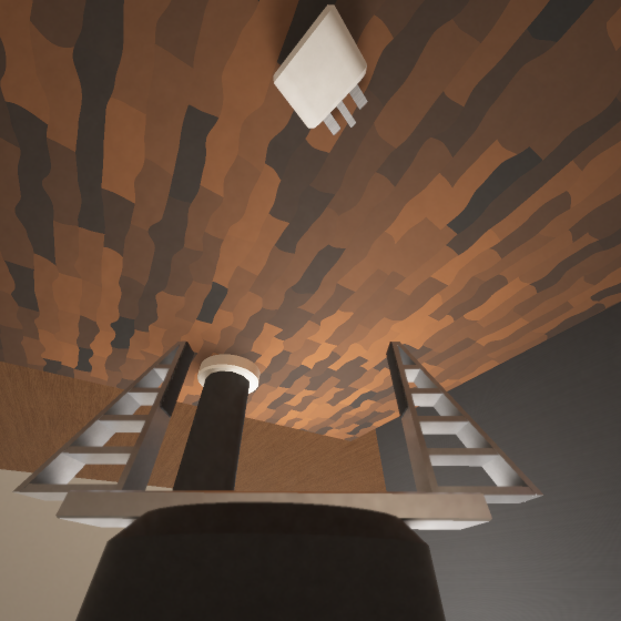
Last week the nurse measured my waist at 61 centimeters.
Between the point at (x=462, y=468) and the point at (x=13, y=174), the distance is 70.9 centimeters.
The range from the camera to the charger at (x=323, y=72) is 14.7 centimeters.
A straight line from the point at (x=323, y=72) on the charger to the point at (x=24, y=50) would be 18.5 centimeters long.
